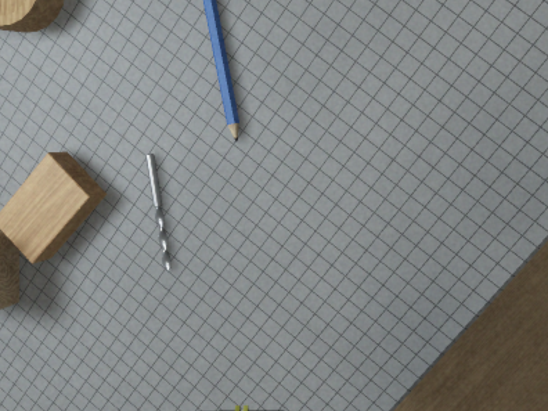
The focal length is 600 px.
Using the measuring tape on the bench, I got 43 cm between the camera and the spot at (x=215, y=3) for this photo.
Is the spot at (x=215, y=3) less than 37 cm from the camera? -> No.
